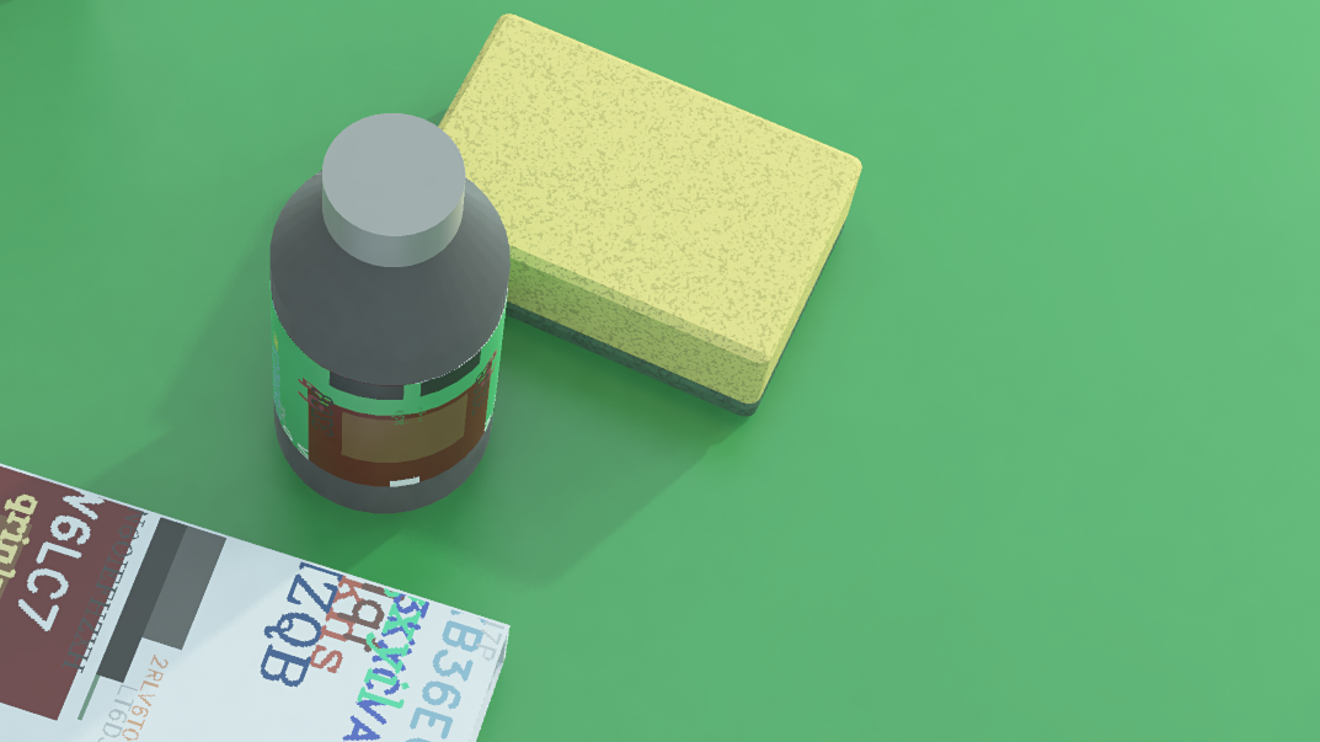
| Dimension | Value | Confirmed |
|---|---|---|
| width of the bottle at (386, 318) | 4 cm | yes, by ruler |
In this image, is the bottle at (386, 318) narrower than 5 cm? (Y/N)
Y
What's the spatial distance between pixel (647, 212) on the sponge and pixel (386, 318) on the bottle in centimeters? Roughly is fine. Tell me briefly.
8 cm
